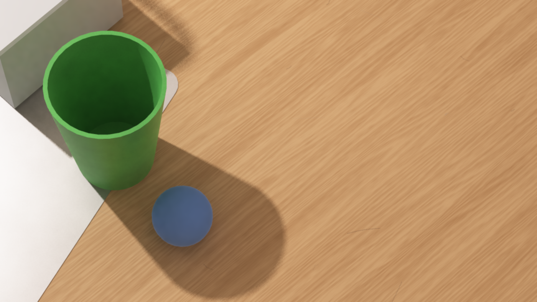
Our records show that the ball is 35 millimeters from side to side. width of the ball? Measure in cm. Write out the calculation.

Physical size ≈ 3.5 cm (as stated)
So the width is 3.5 cm.
